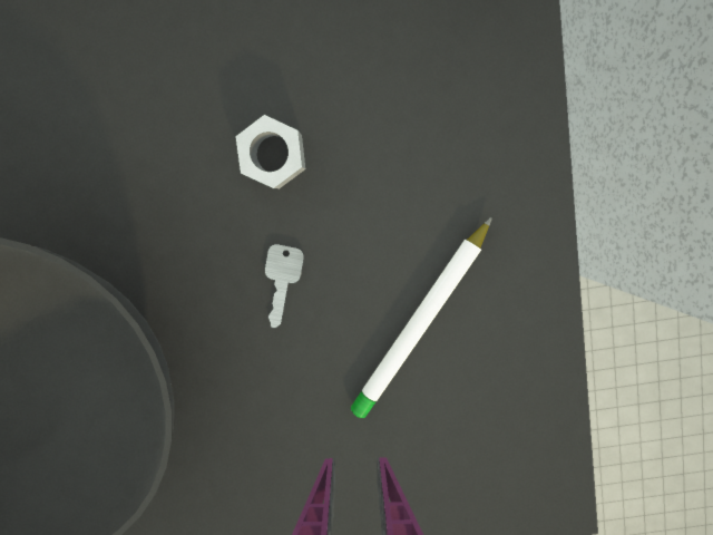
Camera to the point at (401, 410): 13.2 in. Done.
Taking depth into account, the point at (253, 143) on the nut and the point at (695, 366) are 64.2 in apart.
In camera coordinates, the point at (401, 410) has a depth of 13.2 in.
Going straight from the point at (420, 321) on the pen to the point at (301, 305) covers 3.5 in.
